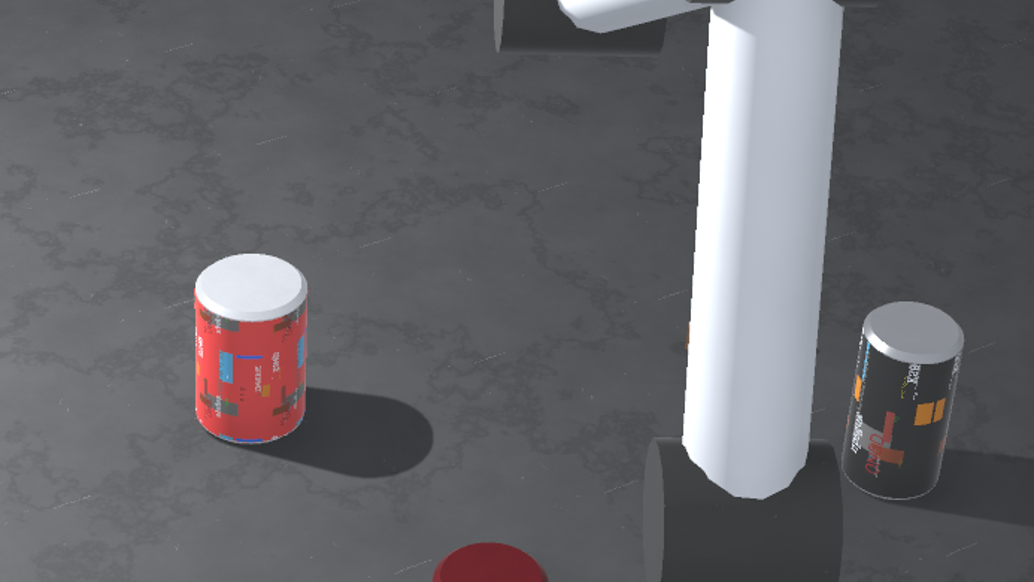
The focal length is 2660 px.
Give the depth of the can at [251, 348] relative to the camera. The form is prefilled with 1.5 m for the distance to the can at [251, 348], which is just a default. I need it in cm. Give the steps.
Real size ≈ 7.2 cm
Opposite edges: (196, 349), (305, 349)
Size in the image = 305 - 196 = 109 px
Distance = focal length × real size / size in the image = 2660 × 7.2 / 109 = 175.7 cm
